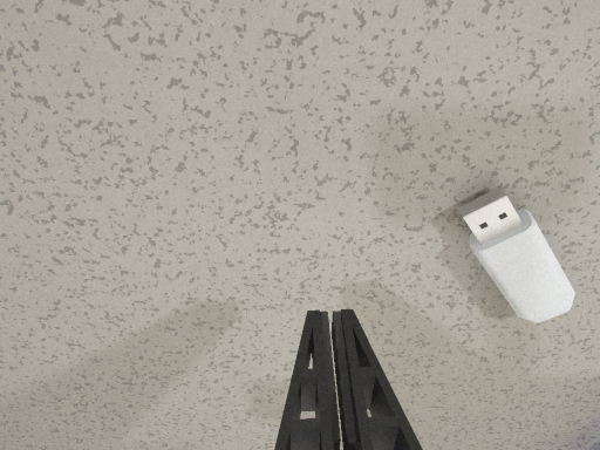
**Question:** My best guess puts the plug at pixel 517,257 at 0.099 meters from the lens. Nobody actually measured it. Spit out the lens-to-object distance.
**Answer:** About 0.135 meters.

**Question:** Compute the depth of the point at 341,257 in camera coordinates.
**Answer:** About 0.146 meters.

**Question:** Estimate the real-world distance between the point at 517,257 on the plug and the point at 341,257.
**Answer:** About 0.048 meters.

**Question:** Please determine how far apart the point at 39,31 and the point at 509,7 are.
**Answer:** About 0.097 meters.

